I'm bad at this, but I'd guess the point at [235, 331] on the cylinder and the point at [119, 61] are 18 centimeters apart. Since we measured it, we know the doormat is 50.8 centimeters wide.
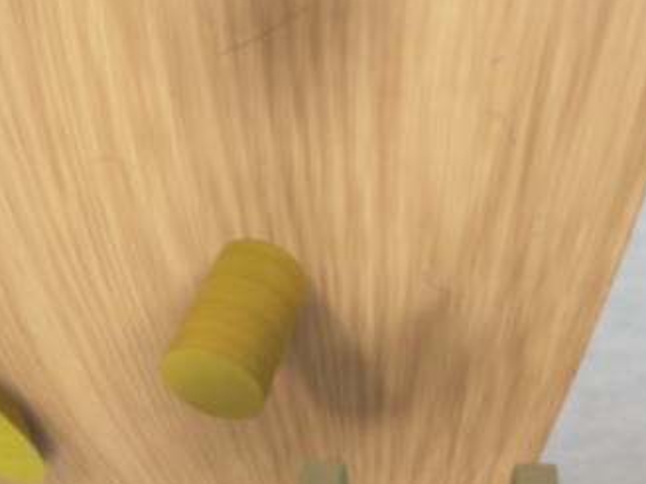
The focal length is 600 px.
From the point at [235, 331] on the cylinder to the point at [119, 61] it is 8.8 centimeters.
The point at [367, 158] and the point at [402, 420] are 12.9 centimeters apart.
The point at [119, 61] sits 17 centimeters from the camera.
